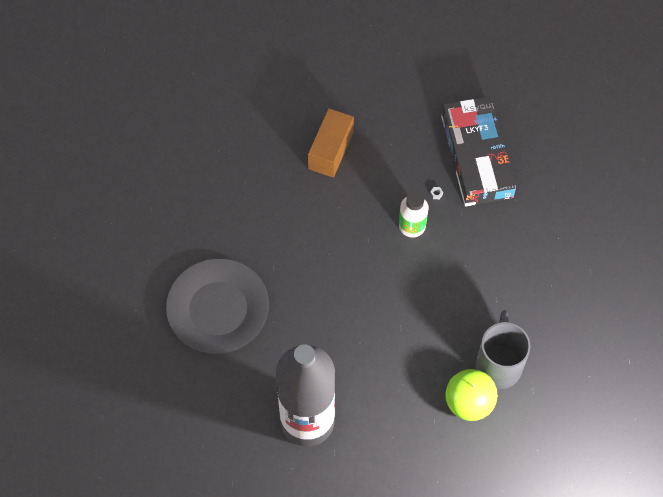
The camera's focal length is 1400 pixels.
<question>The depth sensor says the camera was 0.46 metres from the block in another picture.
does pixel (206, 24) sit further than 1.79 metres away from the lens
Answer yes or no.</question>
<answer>yes</answer>
